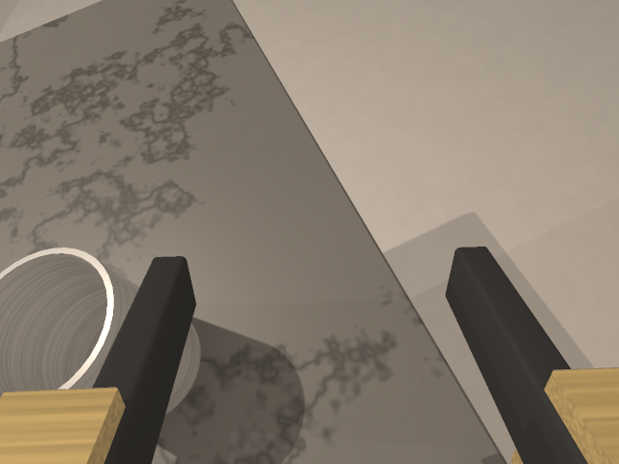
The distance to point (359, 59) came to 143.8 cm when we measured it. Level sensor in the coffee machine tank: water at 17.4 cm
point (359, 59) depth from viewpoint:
143.8 cm
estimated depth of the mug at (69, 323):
24.1 cm
